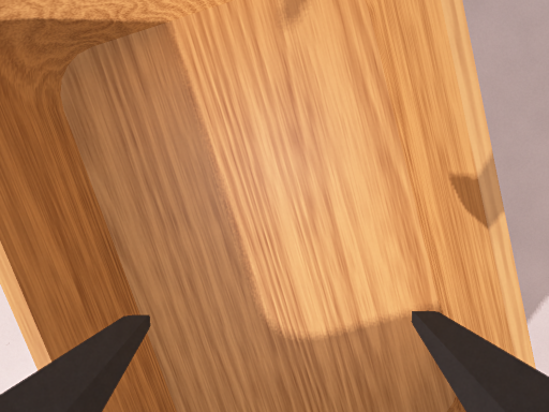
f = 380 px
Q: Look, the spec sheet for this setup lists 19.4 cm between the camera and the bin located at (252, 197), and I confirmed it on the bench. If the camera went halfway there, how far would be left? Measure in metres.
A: 0.097 m.
